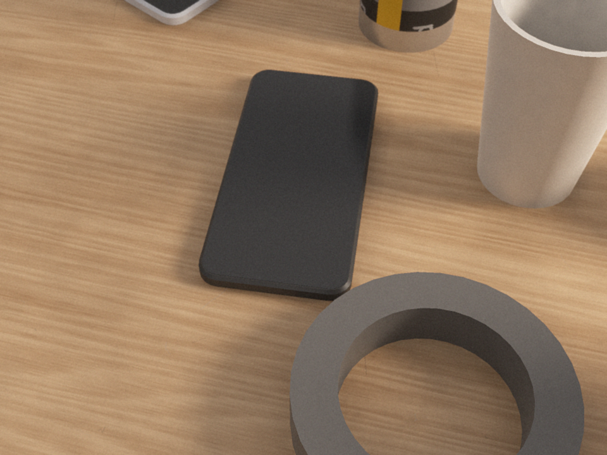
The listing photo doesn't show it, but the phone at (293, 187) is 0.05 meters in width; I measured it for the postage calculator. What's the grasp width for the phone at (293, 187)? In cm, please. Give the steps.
Physical span = 5.0 cm (from the question)
So the width is 5.0 cm.
